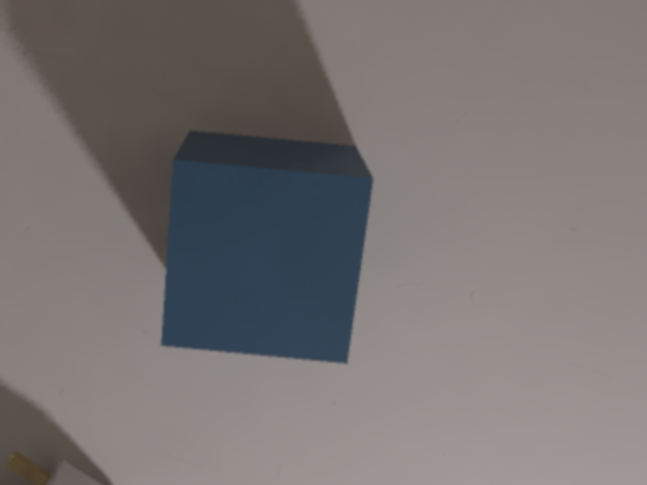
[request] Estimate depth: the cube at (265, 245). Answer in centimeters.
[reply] 29.2
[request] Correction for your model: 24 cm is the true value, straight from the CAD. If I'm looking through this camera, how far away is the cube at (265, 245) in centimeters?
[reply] 24
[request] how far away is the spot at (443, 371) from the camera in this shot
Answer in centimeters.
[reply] 30.7
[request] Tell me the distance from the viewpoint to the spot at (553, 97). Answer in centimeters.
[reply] 28.6
